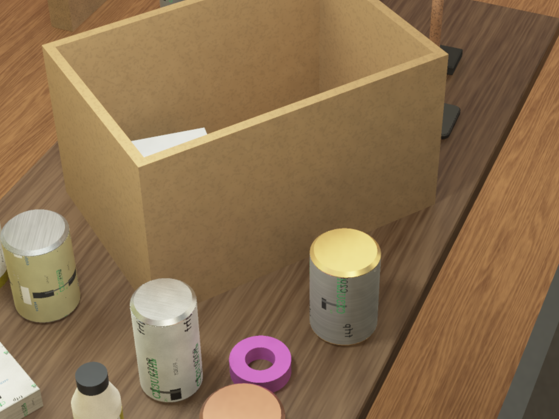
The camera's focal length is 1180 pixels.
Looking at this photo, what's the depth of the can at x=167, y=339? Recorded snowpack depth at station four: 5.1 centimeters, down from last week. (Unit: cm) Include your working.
Actual size ≈ 13.3 cm
Opposite edges: (160, 278), (173, 402)
Size in the image = sqrt((173 - 160)^2 + (402 - 278)^2) = 125 px
Depth = focal length * actual size / size in the image = 1180 * 13.3 / 125 = 125.6 cm
